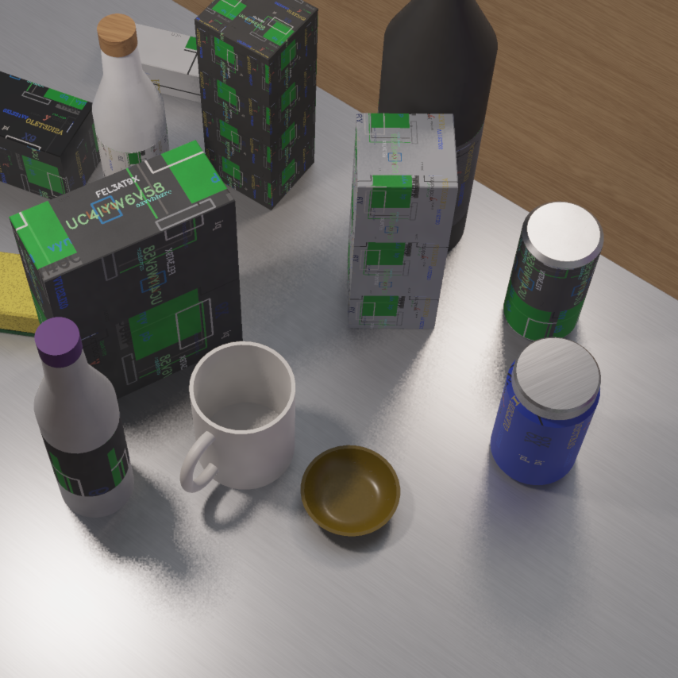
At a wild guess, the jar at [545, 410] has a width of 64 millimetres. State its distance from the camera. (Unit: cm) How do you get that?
Physical size ≈ 6.8 cm
Endpoints: (501, 398), (589, 423)
Size in pixels = √((589 - 501)² + (423 - 398)²) = 91 px
Focal length ≈ 1400 px
Depth = focal length × physical size / size in pixels = 1400 × 6.8 / 91 = 104.6 cm
